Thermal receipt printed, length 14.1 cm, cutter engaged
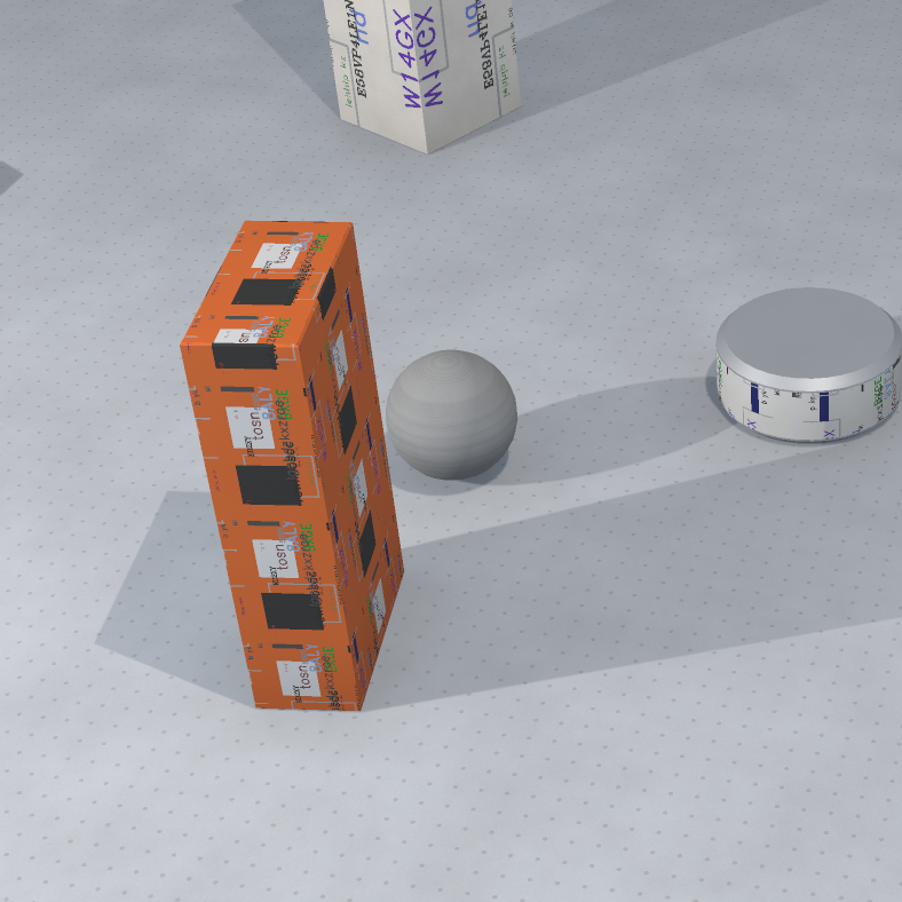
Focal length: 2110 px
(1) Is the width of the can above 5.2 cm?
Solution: Yep.
